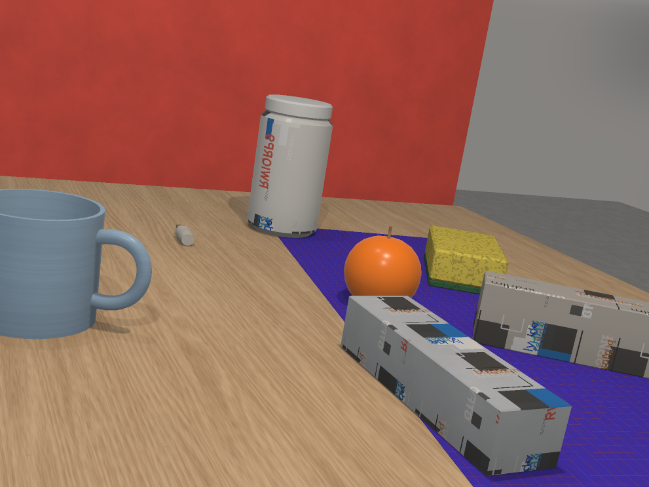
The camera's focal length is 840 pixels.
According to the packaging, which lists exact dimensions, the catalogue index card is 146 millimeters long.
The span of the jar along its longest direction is 141 millimeters.
